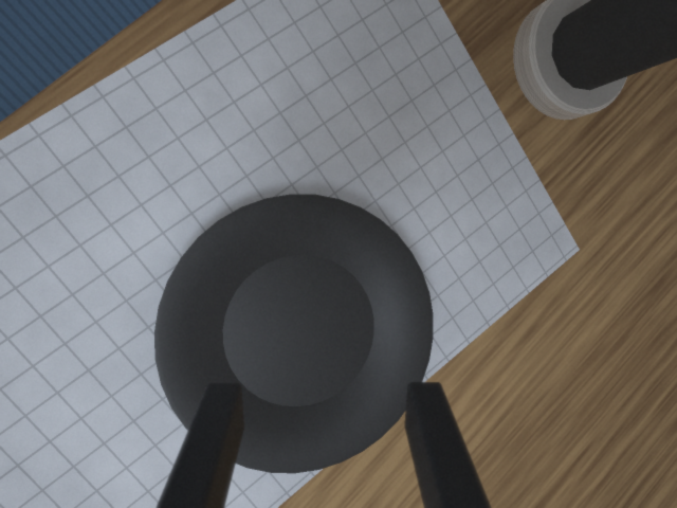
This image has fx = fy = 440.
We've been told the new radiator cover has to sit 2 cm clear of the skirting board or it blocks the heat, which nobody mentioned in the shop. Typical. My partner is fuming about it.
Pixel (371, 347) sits 31 cm from the camera.
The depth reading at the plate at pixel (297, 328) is 29 cm.
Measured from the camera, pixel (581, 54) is 29 cm away.
